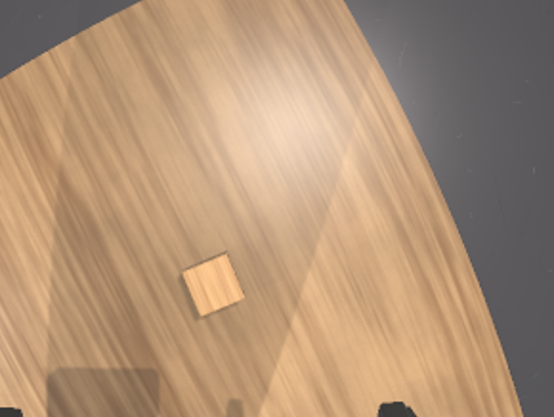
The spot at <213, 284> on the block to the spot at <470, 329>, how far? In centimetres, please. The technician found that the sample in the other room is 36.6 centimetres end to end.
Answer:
18.9 centimetres.
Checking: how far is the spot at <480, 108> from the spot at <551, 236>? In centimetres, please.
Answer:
10.8 centimetres.
